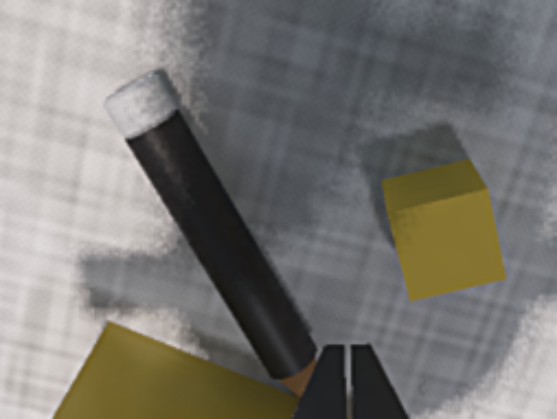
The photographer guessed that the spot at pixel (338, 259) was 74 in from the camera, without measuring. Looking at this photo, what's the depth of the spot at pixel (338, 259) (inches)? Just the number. 6.8
